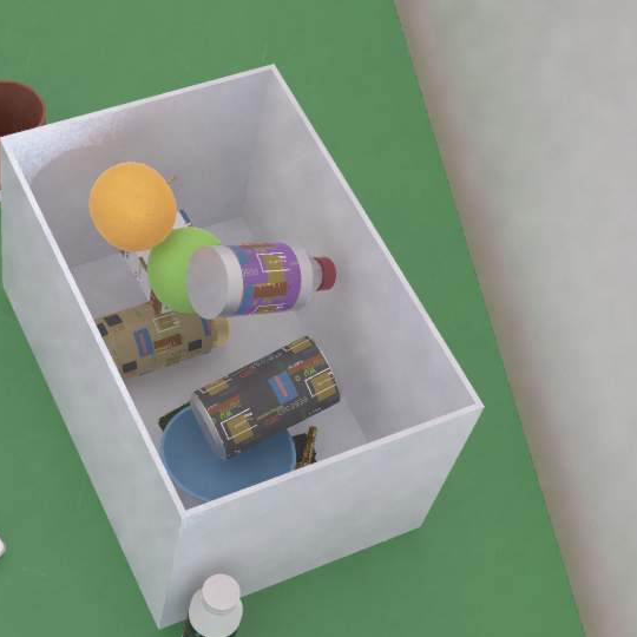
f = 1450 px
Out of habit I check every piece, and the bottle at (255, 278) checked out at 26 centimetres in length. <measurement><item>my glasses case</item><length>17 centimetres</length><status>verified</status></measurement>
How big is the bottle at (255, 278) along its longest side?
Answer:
26 centimetres
